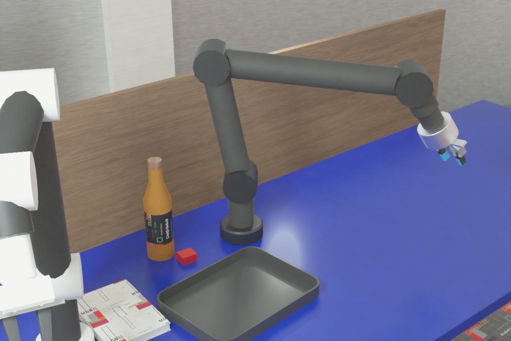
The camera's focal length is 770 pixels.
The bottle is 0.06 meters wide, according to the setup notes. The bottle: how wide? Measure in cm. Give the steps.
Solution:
Physical size = 6.0 cm (as stated)
Answer: 6.0 cm
